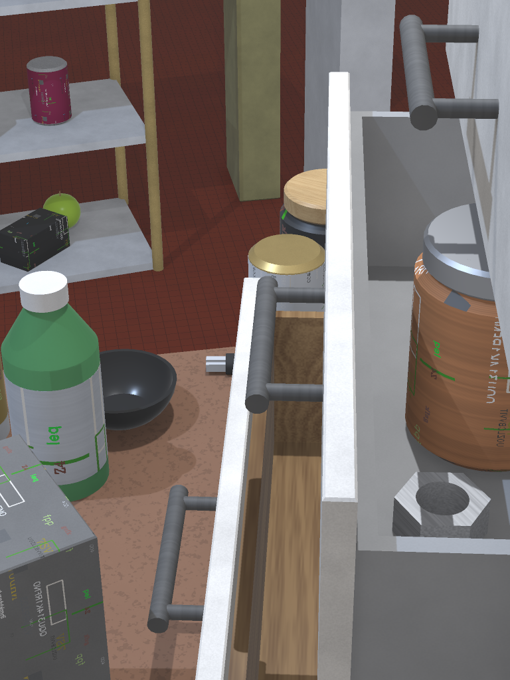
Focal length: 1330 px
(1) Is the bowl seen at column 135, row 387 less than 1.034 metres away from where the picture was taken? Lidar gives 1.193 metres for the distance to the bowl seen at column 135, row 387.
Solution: no
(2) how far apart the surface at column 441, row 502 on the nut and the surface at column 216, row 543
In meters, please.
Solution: around 0.133 metres
